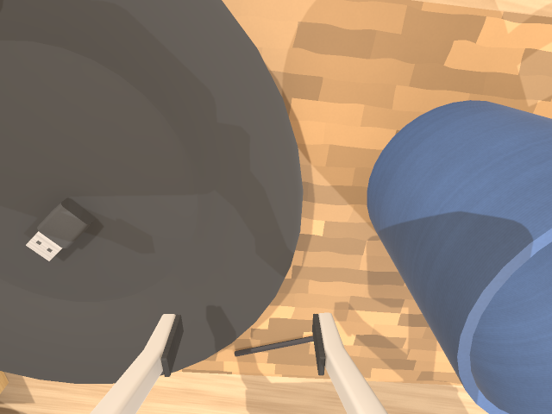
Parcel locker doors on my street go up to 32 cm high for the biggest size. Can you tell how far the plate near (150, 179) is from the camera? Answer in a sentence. Relative to the camera, the plate near (150, 179) sits at a depth of 14.8 cm.
